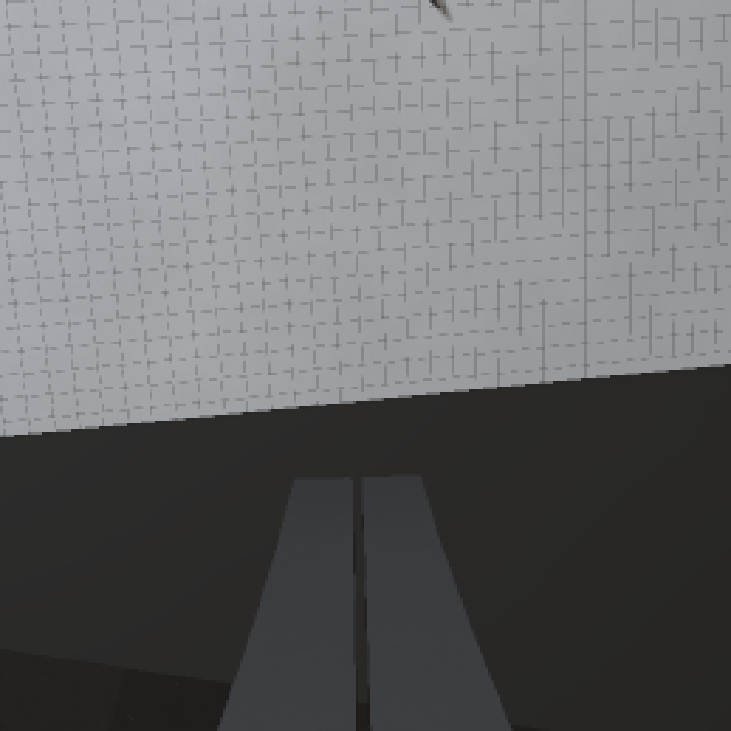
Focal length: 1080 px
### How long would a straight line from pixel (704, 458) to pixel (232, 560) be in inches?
~7.7 inches

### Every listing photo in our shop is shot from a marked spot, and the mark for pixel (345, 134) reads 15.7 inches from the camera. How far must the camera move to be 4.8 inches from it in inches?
10.9 inches

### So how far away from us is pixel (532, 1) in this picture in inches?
~15.4 inches

